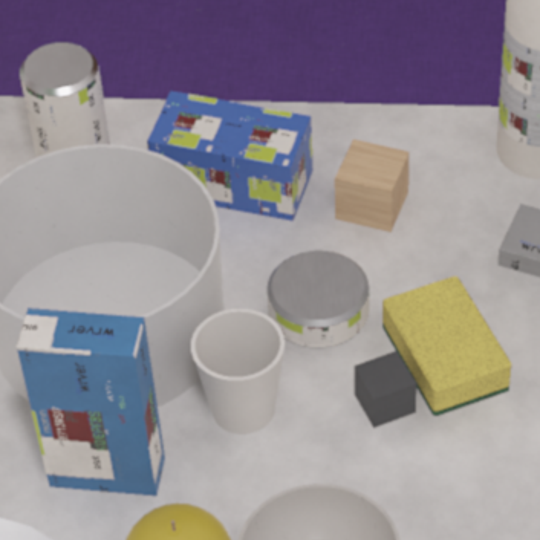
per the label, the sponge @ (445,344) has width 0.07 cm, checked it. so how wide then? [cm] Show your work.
0.07 cm can't be right, so I'll go by the picture.
Depth ≈ 150.4 cm
Endpoints: (407, 367), (485, 322)
Size in pixels = √((485 - 407)² + (367 - 322)²) = 90 px
Focal length ≈ 1860 px
Actual size = depth × size in pixels / focal length = 150.4 × 90 / 1860 = 7.3 cm
